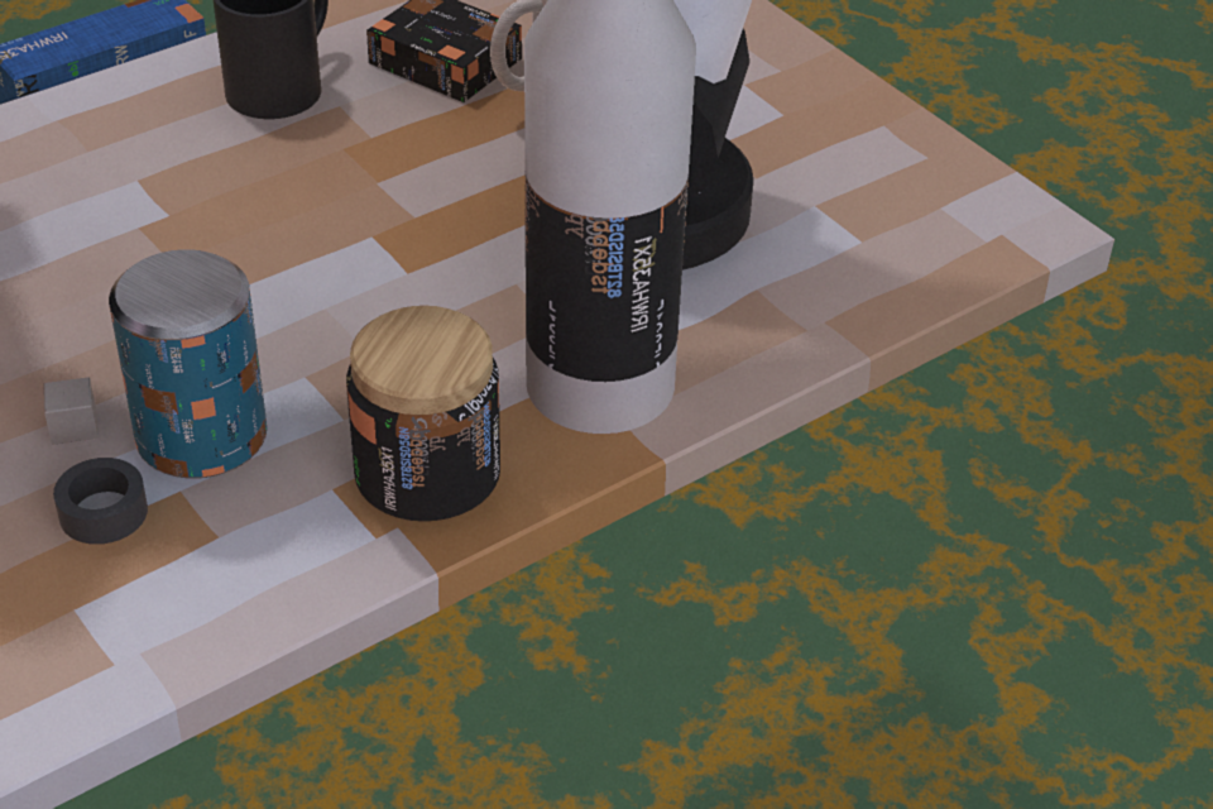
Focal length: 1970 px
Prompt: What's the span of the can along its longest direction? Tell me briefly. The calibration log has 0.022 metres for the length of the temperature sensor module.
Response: Maybe 0.126 metres.

